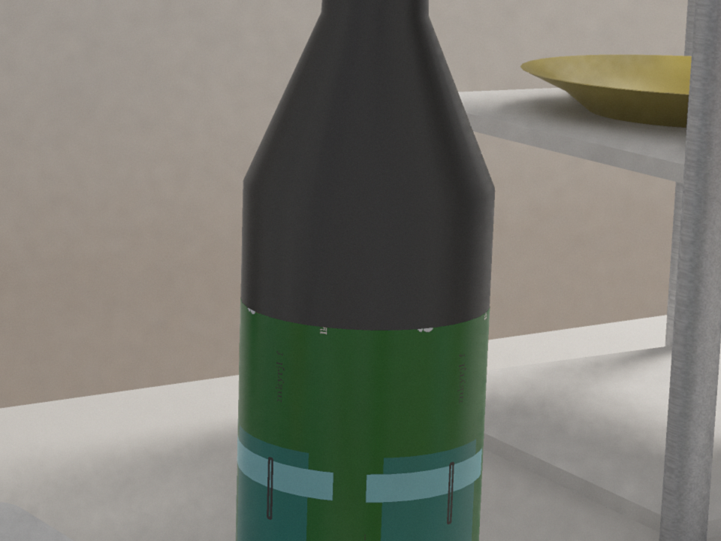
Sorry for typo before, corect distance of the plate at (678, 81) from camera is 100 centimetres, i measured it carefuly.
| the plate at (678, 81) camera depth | 100 centimetres |
